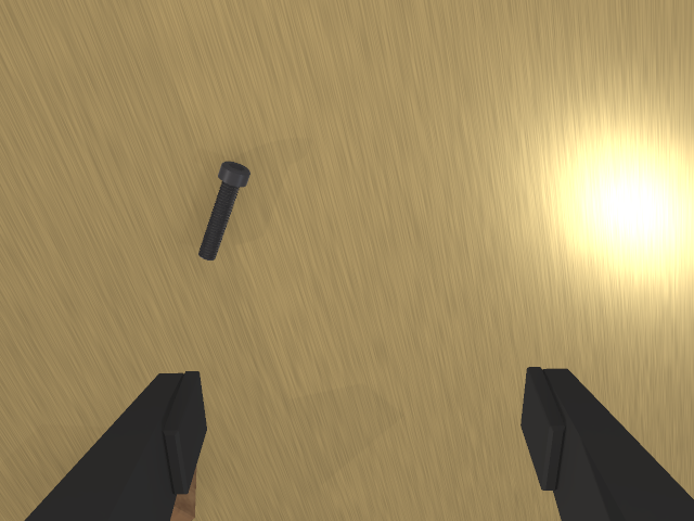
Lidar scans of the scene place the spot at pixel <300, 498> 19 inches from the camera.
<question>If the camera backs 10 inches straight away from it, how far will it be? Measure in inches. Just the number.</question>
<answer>29</answer>
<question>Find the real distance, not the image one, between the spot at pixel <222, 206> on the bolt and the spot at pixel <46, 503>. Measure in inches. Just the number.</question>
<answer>11</answer>
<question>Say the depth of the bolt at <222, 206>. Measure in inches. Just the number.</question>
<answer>14</answer>
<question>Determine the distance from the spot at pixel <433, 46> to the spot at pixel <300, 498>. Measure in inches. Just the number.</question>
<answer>12</answer>
